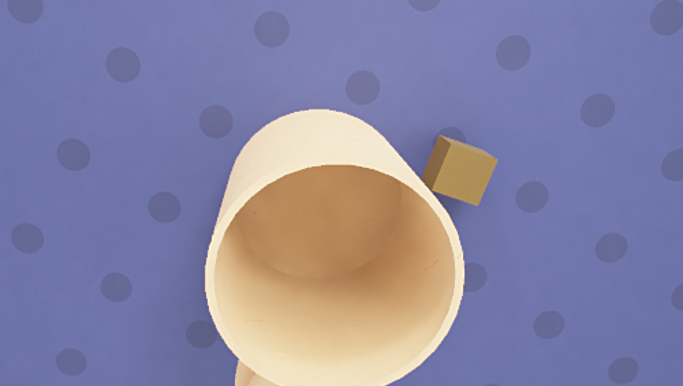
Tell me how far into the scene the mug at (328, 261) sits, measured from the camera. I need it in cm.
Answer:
roughly 33.9cm
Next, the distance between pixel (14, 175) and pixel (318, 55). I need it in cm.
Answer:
roughly 16.1cm
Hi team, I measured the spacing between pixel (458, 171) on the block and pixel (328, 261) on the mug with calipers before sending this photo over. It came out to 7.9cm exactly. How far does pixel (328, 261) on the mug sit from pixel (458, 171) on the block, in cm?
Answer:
7.9cm
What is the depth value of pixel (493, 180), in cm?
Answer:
roughly 33.8cm
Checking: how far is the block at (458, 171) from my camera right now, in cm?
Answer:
roughly 31.1cm
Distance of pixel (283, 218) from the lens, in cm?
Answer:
roughly 32.9cm
